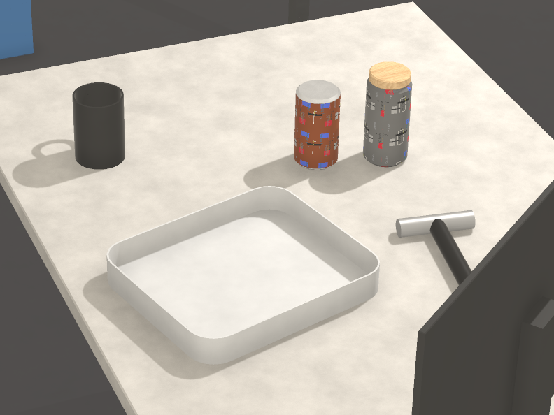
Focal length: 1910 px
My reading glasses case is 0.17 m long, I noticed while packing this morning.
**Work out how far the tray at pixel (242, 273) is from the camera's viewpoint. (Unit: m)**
2.62

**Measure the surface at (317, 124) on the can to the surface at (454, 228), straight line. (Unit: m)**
0.26

